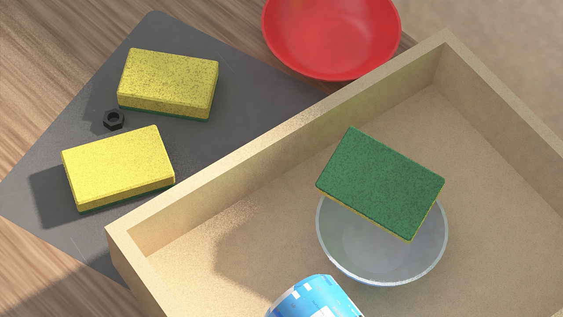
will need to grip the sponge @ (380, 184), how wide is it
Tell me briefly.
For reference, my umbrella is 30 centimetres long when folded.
The width of the sponge @ (380, 184) is 6.6 centimetres.
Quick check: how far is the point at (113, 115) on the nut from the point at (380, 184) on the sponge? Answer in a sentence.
The distance from the point at (113, 115) on the nut to the point at (380, 184) on the sponge is 29.4 centimetres.
